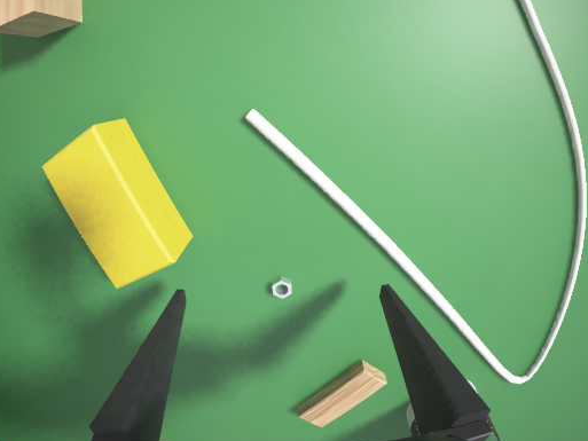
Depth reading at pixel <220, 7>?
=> 5.2 inches
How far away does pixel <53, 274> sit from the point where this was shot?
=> 7.2 inches
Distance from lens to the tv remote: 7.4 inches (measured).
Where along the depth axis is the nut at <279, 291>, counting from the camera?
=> 7.1 inches
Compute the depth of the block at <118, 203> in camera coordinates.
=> 5.2 inches
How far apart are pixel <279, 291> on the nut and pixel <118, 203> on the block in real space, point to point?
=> 3.6 inches
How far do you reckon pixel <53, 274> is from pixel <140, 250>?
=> 3.9 inches
